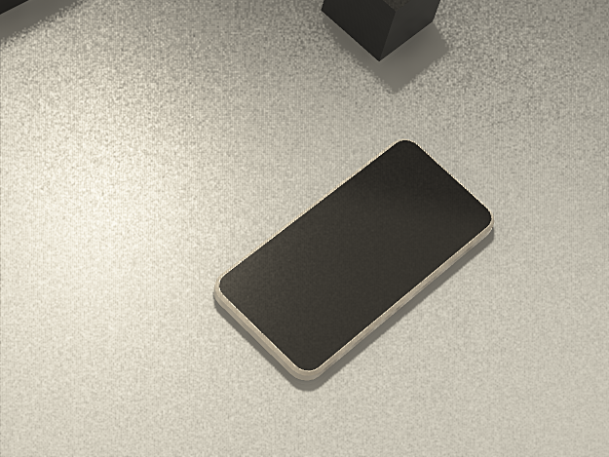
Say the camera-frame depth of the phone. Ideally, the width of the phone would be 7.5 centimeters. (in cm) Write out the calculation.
Actual size: about 7.2 cm
Edge pixels: (310, 204), (398, 309)
Size in pixels = sqrt((398 - 310)^2 + (309 - 204)^2) = 137 px
Focal length: about 1900 px
Distance from the camera = focal length * actual size / size in pixels = 1900 * 7.2 / 137 = 99.9 cm
